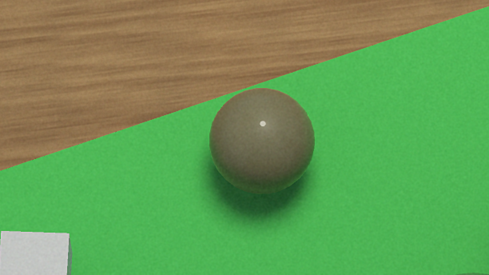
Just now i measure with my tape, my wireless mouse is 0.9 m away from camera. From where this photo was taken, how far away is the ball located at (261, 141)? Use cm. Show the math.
Real size ≈ 5.6 cm
Edge pixels: (209, 141), (314, 141)
Size in the image = 314 − 209 = 105 px
Focal length ≈ 2810 px
Distance = focal length × real size ÷ size in the image = 2810 × 5.6 ÷ 105 = 149.9 cm
